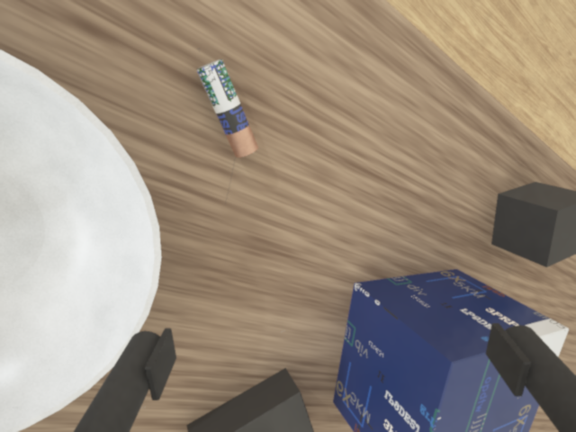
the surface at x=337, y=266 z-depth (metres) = 0.274
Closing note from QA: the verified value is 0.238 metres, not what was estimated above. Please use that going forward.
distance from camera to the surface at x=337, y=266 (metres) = 0.238
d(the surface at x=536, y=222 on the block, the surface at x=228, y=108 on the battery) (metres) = 0.235
